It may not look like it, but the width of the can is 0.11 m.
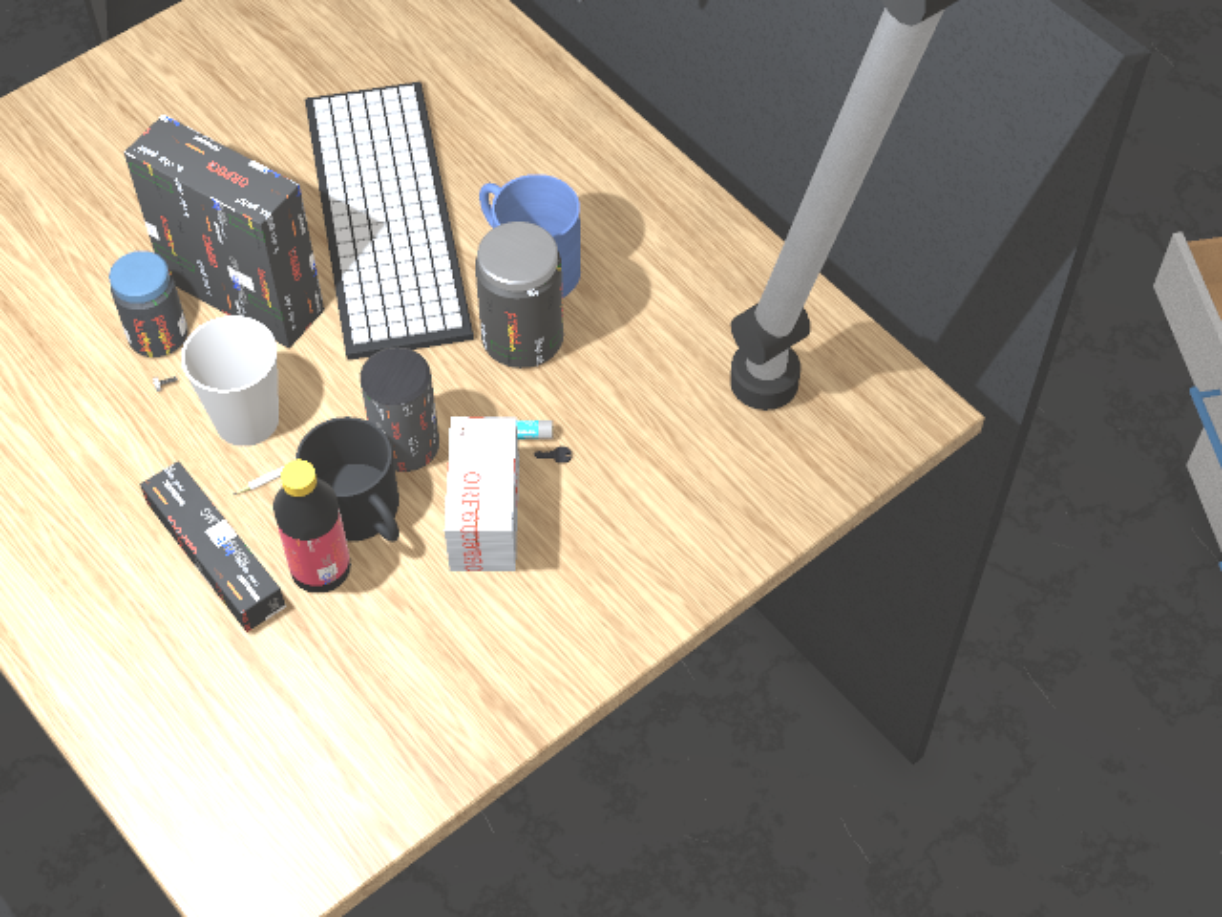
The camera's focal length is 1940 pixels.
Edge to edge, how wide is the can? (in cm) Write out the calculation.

Actual size = 11.0 cm (your figure)
So the width is 11.0 cm.
